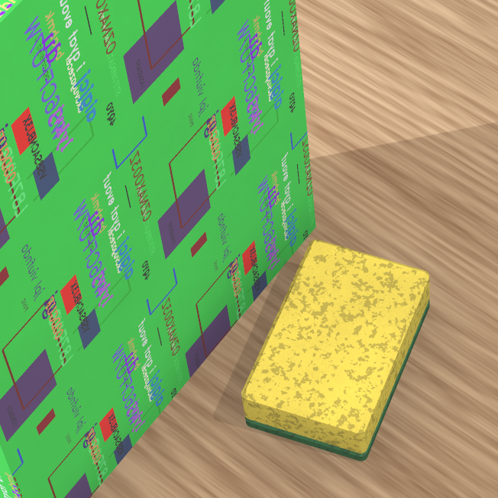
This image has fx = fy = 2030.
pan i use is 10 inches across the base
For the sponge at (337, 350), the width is 2 inches.
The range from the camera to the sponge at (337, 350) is 34 inches.
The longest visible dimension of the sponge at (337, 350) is 4 inches.
